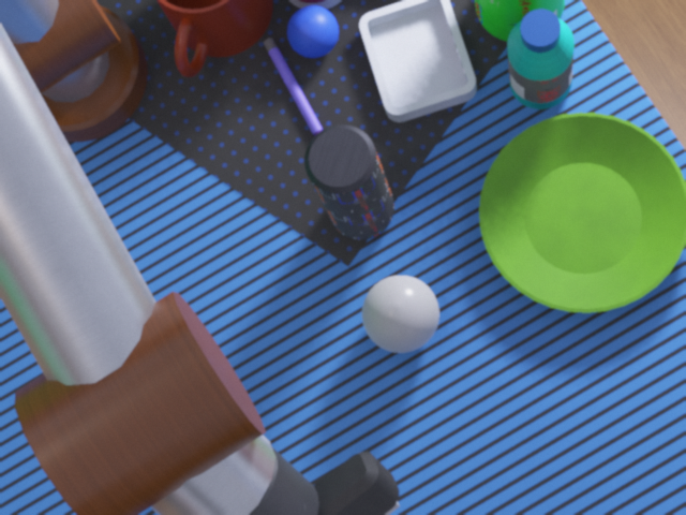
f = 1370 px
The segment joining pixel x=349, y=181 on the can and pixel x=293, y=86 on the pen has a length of 0.19 m.
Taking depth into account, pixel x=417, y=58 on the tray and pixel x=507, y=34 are 0.078 m apart.
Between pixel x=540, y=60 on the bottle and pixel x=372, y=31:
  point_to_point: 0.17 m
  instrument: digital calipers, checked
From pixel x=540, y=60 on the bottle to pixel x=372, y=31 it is 0.17 m.
